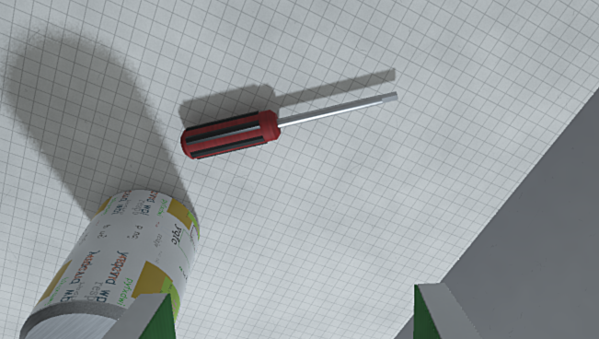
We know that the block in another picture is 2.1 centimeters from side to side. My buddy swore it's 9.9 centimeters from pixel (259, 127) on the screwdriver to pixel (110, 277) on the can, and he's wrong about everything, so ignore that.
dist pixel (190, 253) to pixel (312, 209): 9.2 centimeters
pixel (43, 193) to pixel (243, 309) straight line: 17.7 centimeters
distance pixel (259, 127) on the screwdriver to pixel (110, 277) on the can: 11.7 centimeters
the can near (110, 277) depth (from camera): 23.9 centimeters
